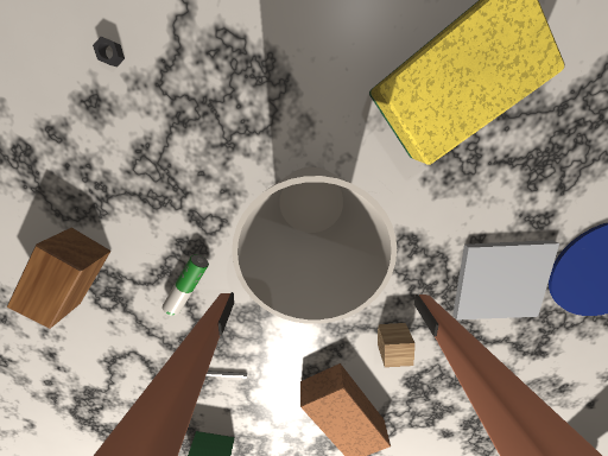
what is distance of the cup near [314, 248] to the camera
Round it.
9 inches
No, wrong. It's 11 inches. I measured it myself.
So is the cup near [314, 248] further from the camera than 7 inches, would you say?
Yep
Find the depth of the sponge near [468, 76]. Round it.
9 inches
